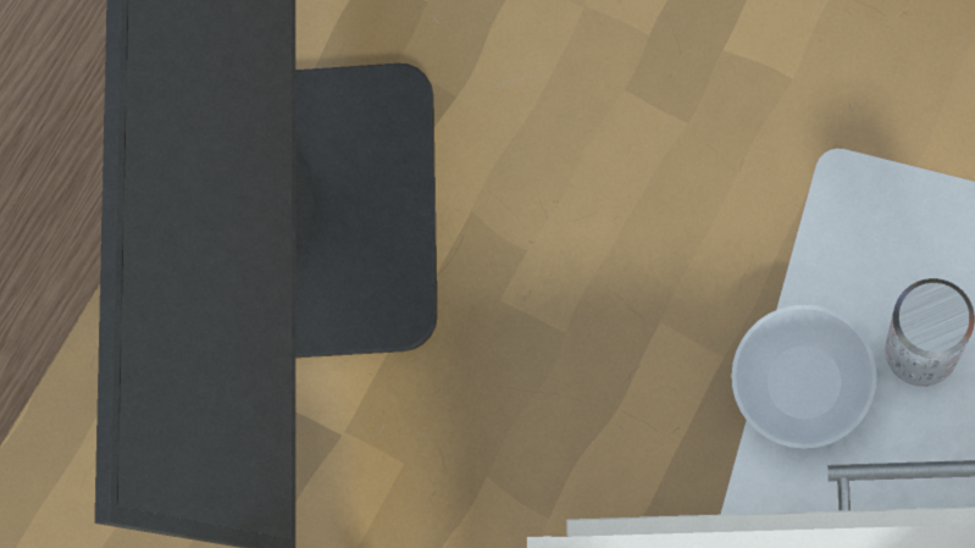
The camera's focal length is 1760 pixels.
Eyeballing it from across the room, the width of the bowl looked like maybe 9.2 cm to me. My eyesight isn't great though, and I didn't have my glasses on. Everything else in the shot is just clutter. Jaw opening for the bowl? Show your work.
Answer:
Depth ≈ 124.5 cm
Edges: (732, 376), (876, 376)
Size in pixels = 876 - 732 = 144 px
Real size = depth · size in pixels / focal length = 124.5 · 144 / 1760 = 10.2 cm
